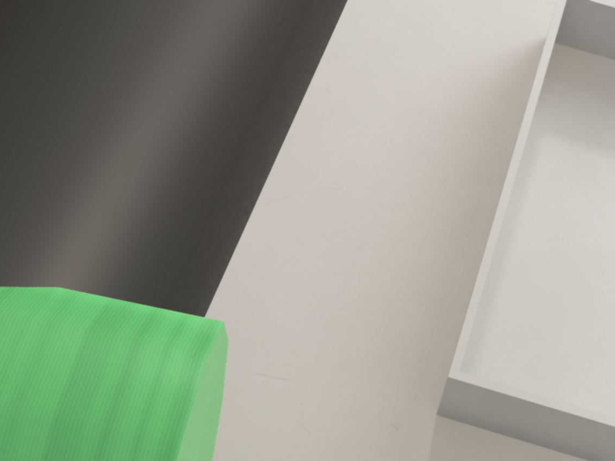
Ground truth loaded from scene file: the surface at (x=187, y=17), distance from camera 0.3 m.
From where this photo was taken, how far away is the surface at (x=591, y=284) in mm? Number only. 729
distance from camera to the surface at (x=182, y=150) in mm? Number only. 288
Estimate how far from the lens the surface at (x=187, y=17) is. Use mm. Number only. 300
